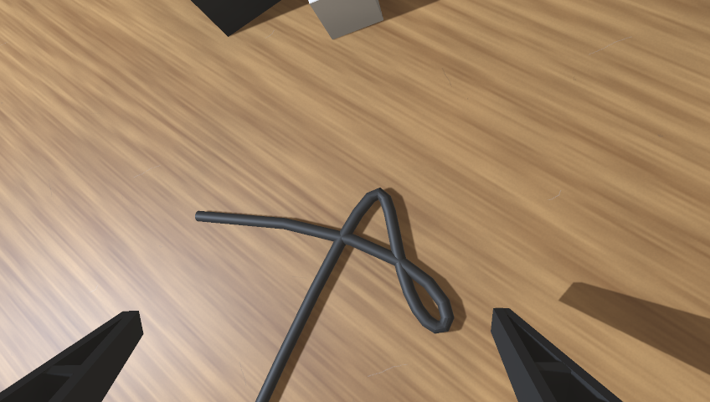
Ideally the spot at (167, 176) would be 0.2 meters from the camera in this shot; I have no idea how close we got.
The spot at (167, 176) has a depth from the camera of 0.256 meters.
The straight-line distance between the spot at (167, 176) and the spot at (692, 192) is 0.244 meters.
